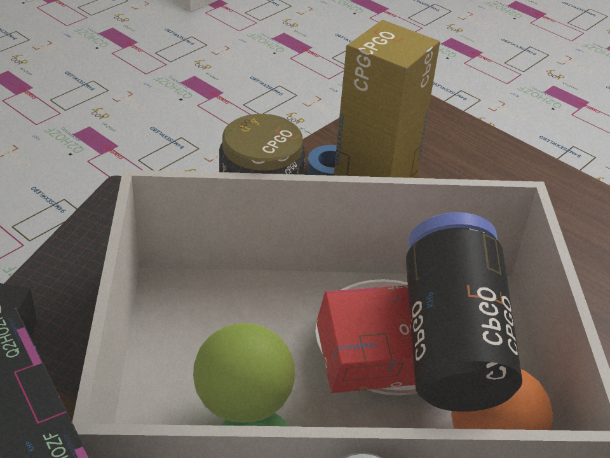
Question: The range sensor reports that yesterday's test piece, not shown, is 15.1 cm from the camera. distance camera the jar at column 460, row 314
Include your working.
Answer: Physical size ≈ 7.6 cm
Edge pixels: (410, 318), (511, 305)
Size in the image = √((511 − 410)² + (318 − 305)²) = 102 px
Focal length ≈ 930 px
Depth = focal length × physical size / size in the image = 930 × 7.6 / 102 = 69.3 cm
